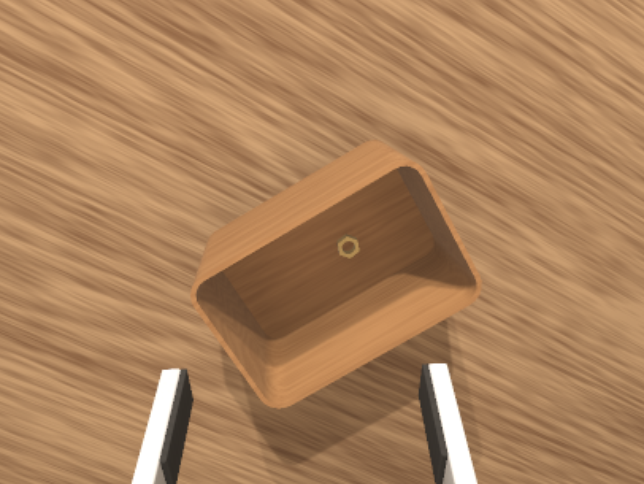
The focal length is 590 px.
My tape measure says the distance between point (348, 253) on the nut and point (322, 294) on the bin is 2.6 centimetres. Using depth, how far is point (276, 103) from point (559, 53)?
Straight line: 13.4 centimetres.
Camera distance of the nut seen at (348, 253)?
28.7 centimetres.
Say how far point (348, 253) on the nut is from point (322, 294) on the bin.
It's 2.6 centimetres, as stated.
